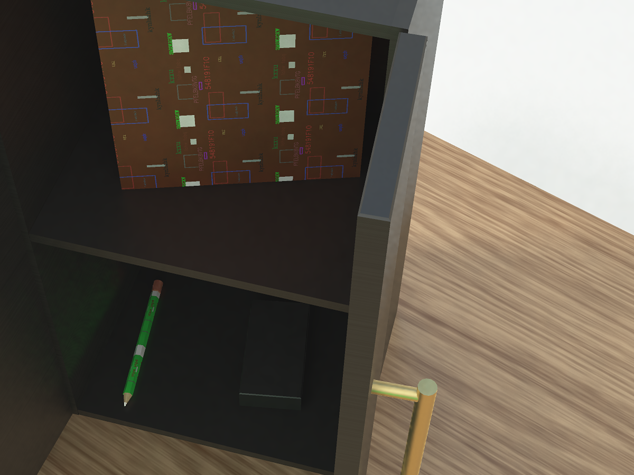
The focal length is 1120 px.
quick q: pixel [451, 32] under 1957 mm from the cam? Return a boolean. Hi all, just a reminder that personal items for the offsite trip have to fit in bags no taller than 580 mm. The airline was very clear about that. false
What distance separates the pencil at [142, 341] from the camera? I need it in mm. 975 mm or so.
